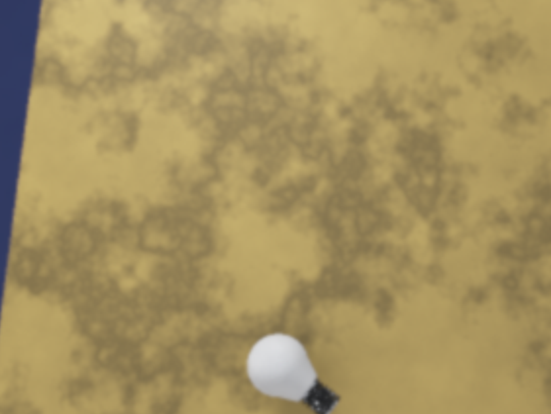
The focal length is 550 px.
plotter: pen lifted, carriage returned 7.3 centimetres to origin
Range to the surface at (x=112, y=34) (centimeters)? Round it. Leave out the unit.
34
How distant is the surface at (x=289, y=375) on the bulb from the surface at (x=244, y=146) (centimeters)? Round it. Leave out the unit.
13
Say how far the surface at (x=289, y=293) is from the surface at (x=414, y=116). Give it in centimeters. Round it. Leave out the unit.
12
